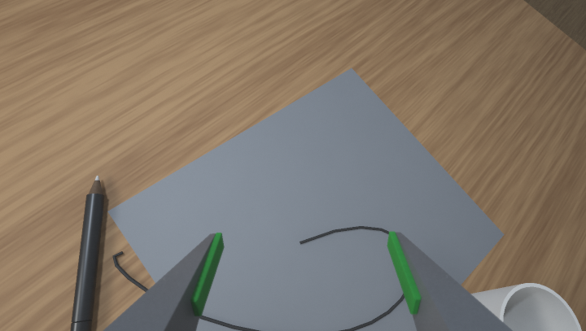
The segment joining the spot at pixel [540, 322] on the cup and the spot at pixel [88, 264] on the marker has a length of 41 centimeters.
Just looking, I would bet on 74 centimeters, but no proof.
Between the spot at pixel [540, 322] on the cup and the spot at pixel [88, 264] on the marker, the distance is 41 centimeters.
